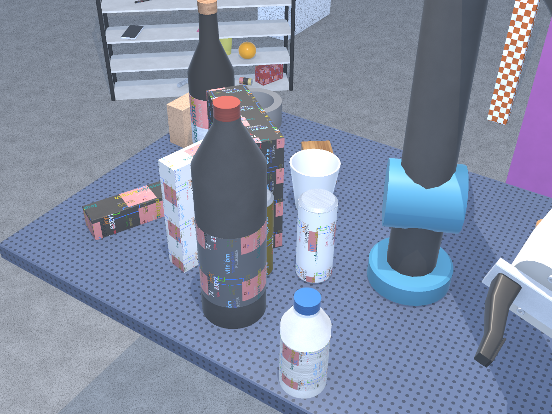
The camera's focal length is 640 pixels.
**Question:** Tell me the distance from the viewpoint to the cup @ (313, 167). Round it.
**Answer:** ~106 centimetres

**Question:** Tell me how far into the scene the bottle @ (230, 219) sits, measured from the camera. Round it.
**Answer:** ~74 centimetres

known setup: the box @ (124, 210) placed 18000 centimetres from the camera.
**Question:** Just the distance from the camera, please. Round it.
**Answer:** I think there's been a mix-up: it looks like 99 centimetres, not 18000 centimetres.

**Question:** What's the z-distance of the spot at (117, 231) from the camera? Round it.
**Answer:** ~100 centimetres

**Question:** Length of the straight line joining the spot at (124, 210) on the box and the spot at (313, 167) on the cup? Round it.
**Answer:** ~31 centimetres

